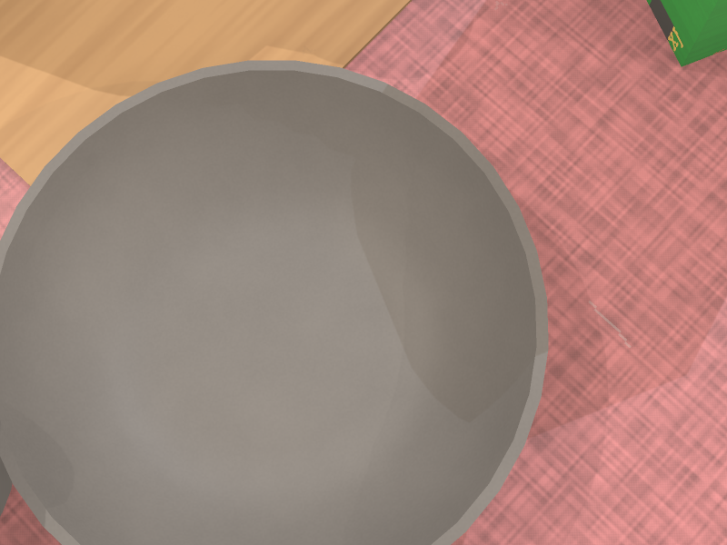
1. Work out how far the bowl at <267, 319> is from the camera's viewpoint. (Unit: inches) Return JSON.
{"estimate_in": 12}
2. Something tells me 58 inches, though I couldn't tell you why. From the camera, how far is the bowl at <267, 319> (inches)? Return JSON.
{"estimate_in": 12}
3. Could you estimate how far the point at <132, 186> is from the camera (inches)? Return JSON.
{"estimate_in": 12}
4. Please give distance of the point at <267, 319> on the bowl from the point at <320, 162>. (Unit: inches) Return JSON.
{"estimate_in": 1.9}
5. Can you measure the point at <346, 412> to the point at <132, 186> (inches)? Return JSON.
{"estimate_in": 3.4}
